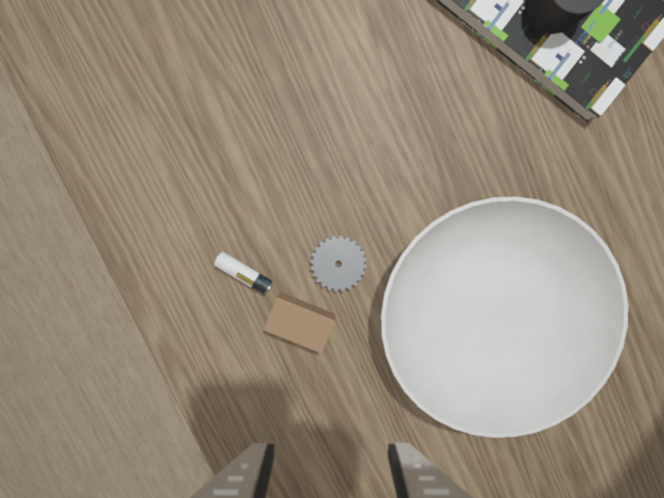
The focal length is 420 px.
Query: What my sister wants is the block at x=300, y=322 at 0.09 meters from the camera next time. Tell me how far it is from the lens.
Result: 0.35 meters
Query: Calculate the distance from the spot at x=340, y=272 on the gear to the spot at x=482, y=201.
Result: 0.13 meters
